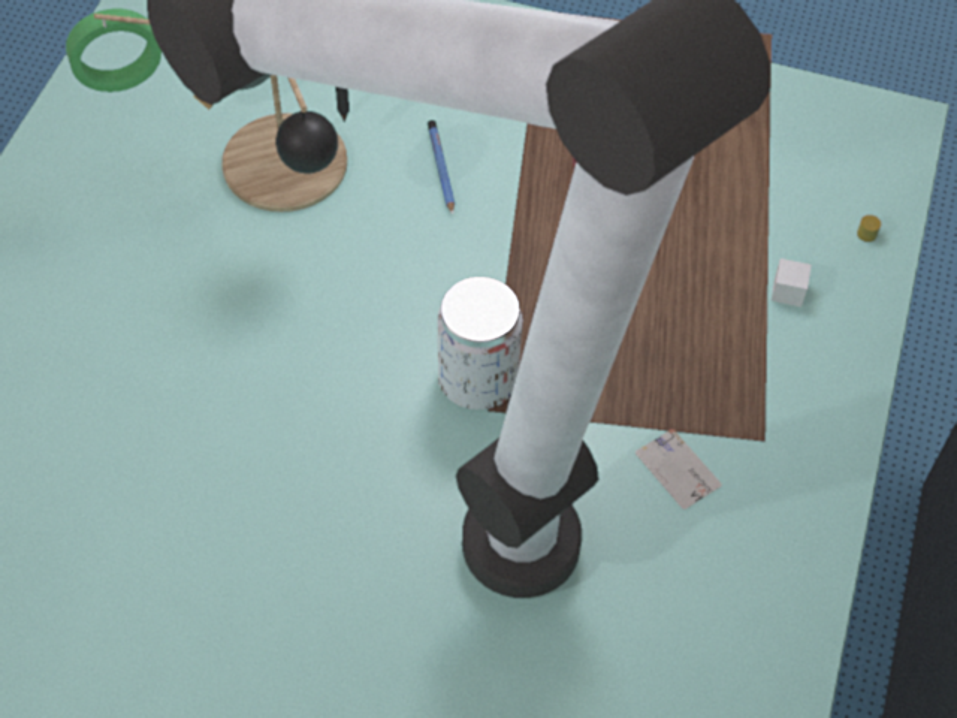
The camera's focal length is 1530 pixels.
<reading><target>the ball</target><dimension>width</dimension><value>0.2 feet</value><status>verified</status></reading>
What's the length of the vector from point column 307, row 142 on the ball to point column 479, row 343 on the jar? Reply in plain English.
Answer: I get 0.8 feet.
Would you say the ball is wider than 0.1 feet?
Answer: Yes
